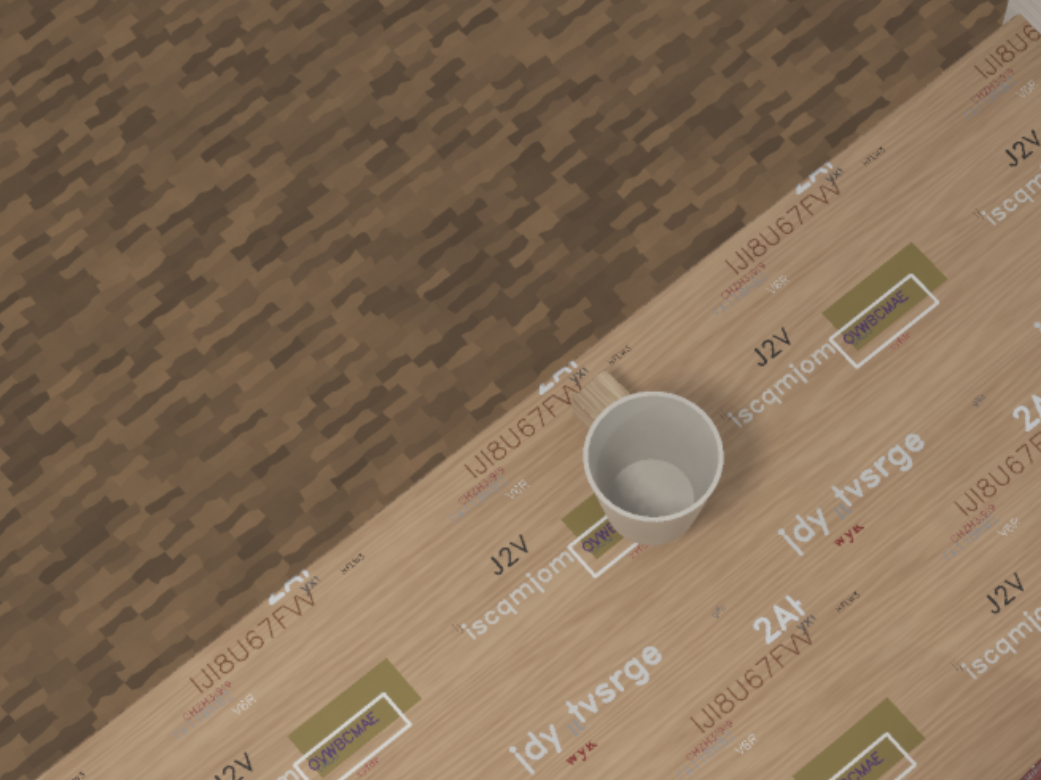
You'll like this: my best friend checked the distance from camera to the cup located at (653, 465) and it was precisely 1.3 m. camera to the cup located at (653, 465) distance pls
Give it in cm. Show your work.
Depth = 130.0 cm (given)
So the depth is 130.0 cm.
